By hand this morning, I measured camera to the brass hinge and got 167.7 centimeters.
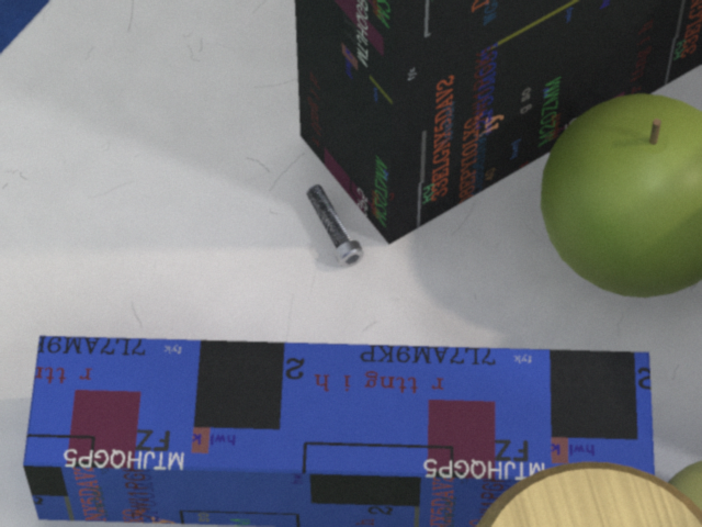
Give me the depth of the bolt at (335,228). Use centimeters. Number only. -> 71.8
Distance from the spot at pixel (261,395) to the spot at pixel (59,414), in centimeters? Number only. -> 6
